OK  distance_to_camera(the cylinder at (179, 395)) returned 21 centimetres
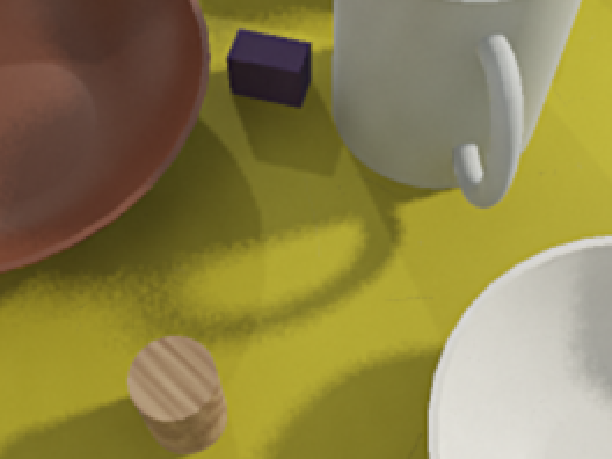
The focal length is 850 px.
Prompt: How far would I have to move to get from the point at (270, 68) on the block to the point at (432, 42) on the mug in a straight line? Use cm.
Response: 7.4 centimetres

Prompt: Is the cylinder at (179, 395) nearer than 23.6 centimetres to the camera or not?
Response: yes

